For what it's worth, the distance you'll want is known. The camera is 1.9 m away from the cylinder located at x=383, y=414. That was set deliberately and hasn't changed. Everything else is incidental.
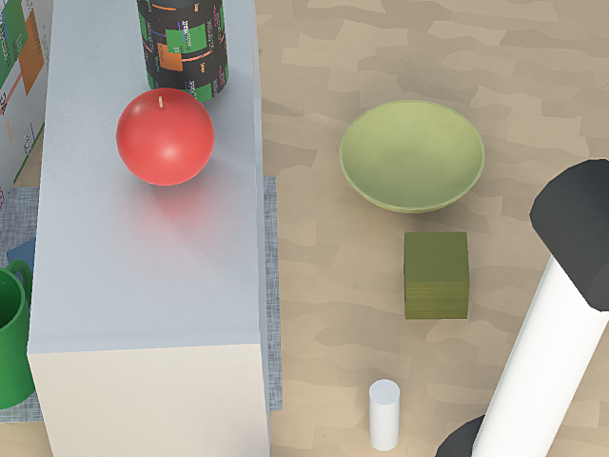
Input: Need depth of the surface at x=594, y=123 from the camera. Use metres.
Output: 2.24 m.
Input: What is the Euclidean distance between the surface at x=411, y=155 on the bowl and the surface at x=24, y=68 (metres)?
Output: 0.48 m.
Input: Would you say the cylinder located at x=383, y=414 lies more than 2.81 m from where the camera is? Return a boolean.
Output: False
